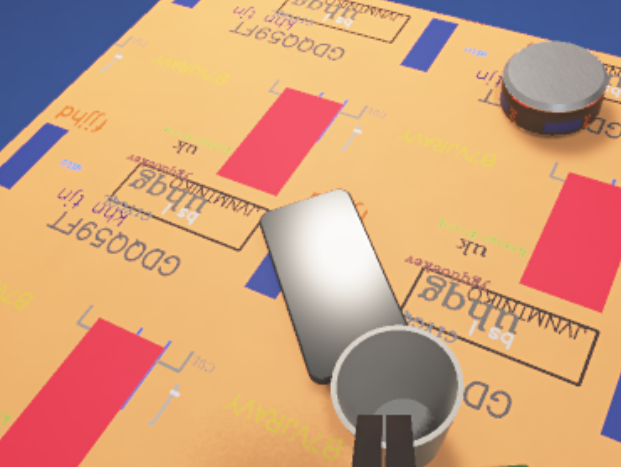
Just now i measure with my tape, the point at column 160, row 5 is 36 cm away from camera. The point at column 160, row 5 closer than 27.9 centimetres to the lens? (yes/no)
No
